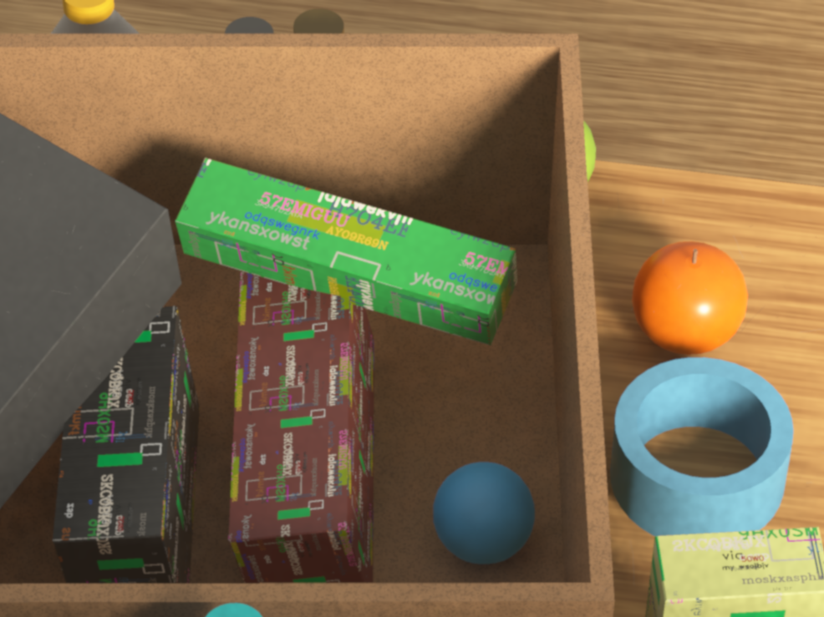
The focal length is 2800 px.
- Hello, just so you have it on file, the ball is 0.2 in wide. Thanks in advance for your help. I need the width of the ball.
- 0.2 in can't be right. It looks like about 0.2ft.
